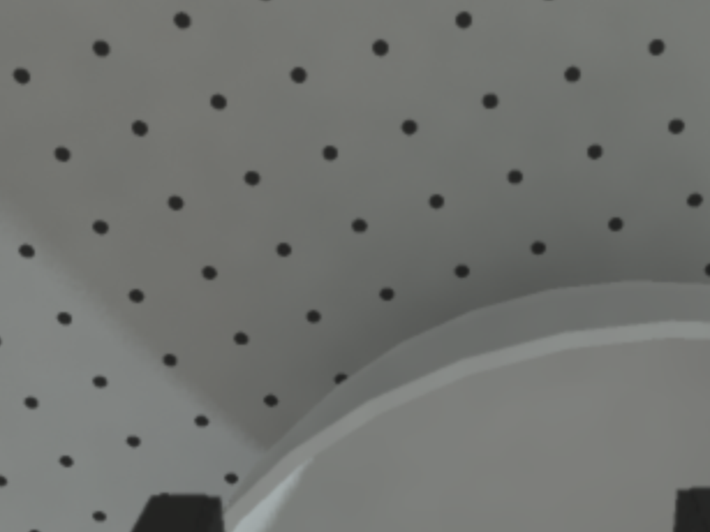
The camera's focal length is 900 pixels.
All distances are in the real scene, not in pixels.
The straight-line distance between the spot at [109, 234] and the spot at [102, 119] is 0.028 m.
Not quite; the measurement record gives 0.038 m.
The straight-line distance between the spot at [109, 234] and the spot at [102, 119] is 0.038 m.
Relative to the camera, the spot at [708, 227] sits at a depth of 0.276 m.
